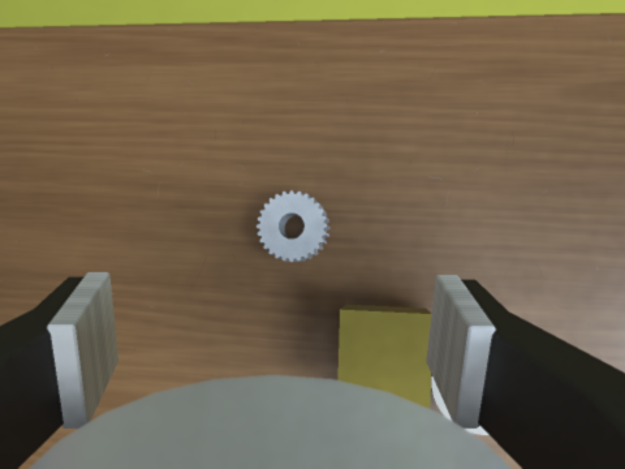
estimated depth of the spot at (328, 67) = 30cm
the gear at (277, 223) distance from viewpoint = 28.2cm
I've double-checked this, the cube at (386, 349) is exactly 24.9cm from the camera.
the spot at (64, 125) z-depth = 31.8cm
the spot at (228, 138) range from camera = 30.5cm
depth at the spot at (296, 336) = 29.4cm
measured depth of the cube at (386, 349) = 24.9cm
